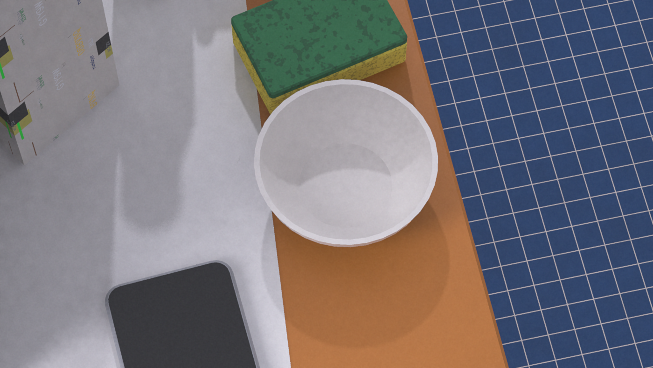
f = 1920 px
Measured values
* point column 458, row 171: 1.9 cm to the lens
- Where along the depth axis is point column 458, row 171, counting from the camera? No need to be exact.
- Roughly 1.9 meters. The 1.9 cm figure must have the wrong number or unit.
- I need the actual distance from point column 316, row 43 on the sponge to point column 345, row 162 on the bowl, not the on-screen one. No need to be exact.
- 0.07 meters.
